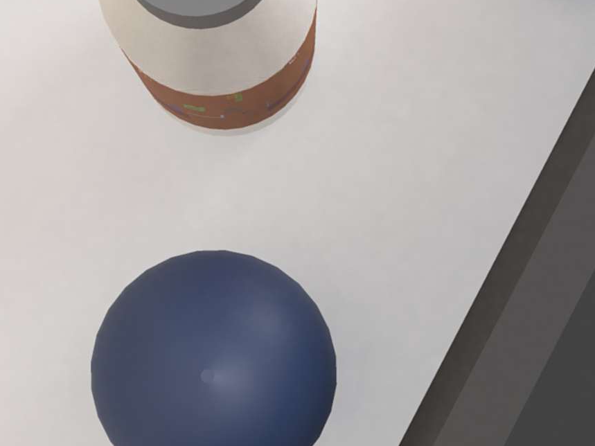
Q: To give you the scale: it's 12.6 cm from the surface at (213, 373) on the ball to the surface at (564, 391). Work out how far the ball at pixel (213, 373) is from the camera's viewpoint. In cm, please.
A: In camera coordinates, the ball at pixel (213, 373) has a depth of 45.5 cm.
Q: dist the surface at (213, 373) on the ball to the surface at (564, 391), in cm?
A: The surface at (213, 373) on the ball and the surface at (564, 391) are 12.6 cm apart.
